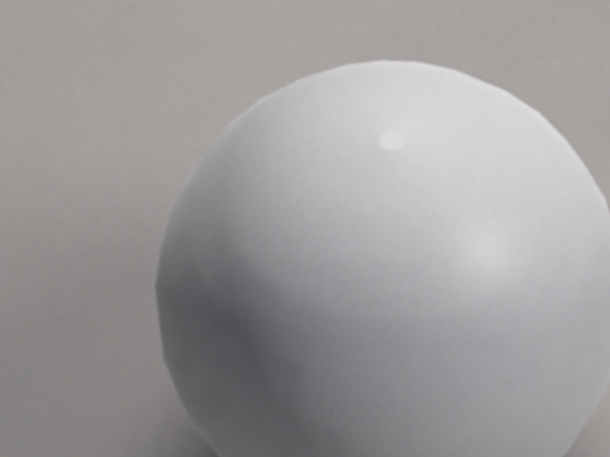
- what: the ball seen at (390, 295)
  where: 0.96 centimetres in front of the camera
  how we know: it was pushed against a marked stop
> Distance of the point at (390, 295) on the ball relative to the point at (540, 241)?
about 2.1 centimetres
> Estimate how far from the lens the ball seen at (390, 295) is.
That 0.96 centimetres doesn't fit this picture. I'd estimate 27.6 centimetres.
